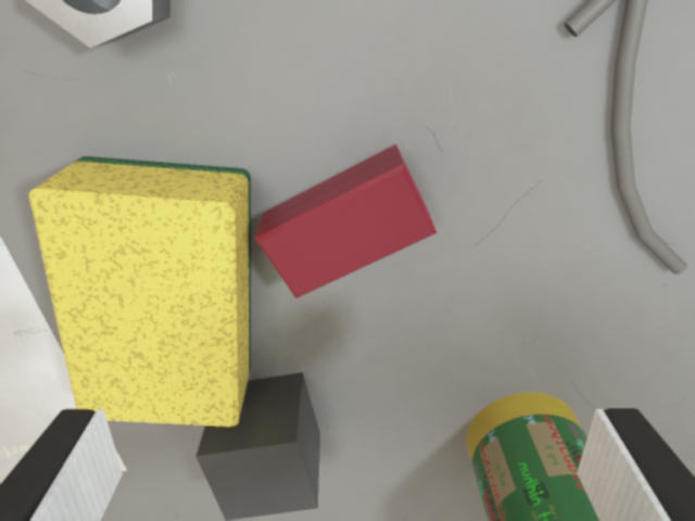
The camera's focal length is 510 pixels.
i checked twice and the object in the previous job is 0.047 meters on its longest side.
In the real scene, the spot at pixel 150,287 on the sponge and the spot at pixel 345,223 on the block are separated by 0.073 meters, point to point.
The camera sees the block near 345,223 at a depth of 0.183 meters.
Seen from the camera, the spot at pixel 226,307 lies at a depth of 0.186 meters.
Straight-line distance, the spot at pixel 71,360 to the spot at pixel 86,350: 0.009 meters.
